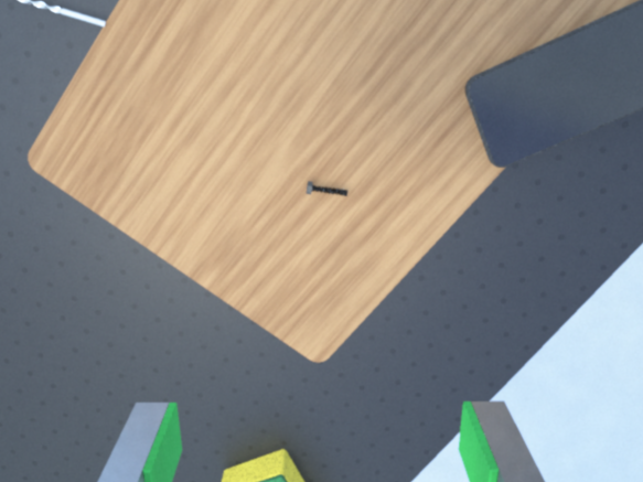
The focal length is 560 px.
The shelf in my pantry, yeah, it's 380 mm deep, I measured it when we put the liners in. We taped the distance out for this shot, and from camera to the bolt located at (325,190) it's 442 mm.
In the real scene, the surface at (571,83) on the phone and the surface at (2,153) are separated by 443 mm, point to point.
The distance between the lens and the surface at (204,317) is 493 mm.
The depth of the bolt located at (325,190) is 442 mm.
